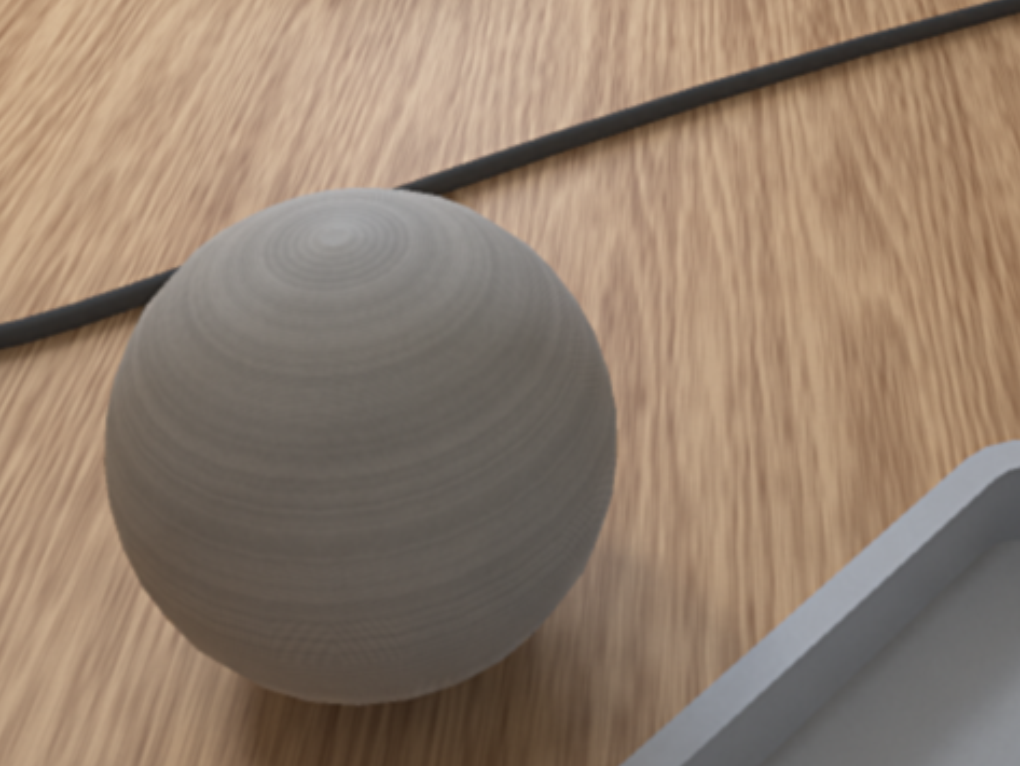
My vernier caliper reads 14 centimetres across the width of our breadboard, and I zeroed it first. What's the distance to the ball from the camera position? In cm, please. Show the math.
Actual size ≈ 6.2 cm
Endpoints: (104, 446), (615, 446)
Size in the image = 615 - 104 = 511 px
Focal length ≈ 1500 px
Distance from the camera = focal length * actual size / size in the image = 1500 * 6.2 / 511 = 18.2 cm
